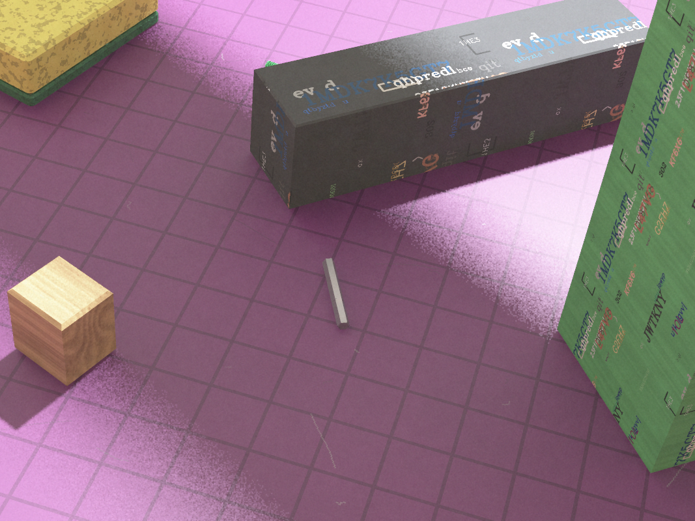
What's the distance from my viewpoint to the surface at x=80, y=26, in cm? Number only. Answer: 57.7
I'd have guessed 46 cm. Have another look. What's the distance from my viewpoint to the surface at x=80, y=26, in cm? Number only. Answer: 57.7
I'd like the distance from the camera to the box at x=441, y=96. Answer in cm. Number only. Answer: 53.7
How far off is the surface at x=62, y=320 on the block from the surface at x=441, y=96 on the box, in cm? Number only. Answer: 18.9
